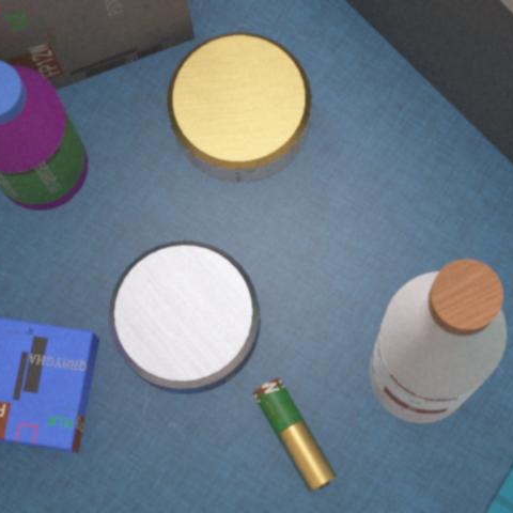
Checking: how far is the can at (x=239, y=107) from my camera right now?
approximately 795mm
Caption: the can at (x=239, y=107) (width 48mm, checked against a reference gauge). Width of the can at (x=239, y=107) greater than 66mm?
no
